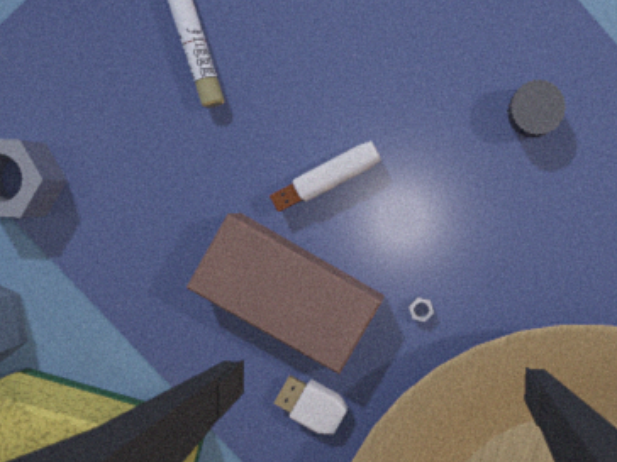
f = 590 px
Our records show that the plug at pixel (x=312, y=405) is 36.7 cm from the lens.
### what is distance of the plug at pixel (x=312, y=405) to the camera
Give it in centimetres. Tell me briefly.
Using the given value, 36.7 cm.

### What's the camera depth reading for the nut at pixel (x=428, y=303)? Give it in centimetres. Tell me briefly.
35.3 cm.

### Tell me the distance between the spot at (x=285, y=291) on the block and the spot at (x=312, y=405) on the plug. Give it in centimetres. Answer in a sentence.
It comes to 7.4 cm.

